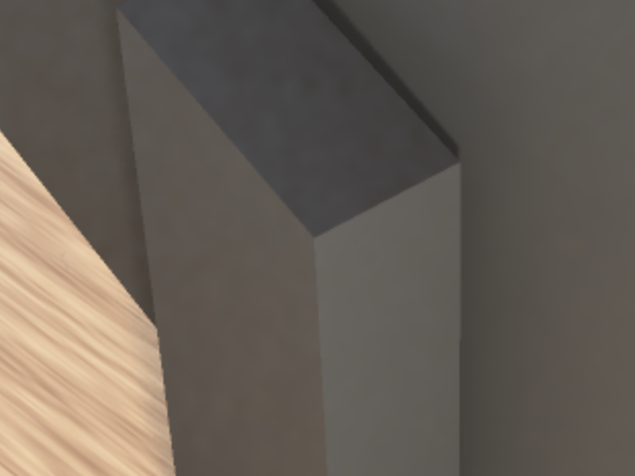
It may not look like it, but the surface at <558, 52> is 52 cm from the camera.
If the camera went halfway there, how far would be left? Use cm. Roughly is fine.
That comes to 26 cm.
